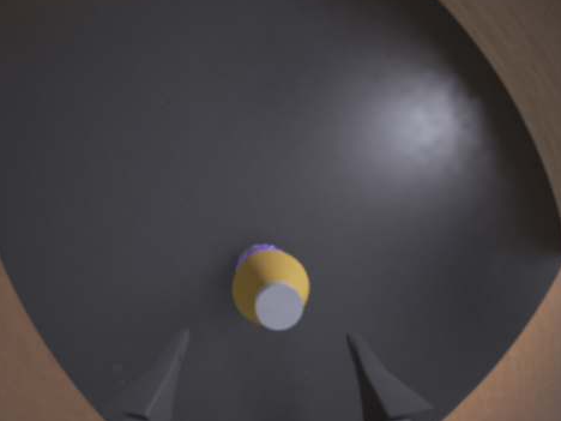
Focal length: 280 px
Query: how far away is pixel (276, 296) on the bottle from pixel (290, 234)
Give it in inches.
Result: around 7.8 inches
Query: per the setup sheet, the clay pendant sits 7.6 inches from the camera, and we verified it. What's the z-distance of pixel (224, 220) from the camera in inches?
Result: around 13.9 inches
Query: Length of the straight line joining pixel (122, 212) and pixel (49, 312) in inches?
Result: around 8.5 inches
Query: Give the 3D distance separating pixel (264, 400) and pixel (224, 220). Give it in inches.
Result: around 10.7 inches
